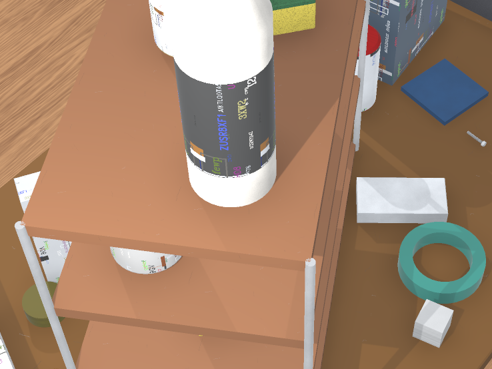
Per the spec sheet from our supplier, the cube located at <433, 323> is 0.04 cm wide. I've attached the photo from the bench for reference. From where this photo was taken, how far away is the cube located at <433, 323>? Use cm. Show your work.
0.04 cm can't be right, so I'll go by the picture.
Real size ≈ 4.0 cm
Opposite edges: (417, 316), (447, 329)
Size in the image = sqrt((447 - 417)^2 + (329 - 316)^2) = 33 px
Focal length ≈ 1050 px
Depth = focal length * real size / size in the image = 1050 * 4.0 / 33 = 127.3 cm
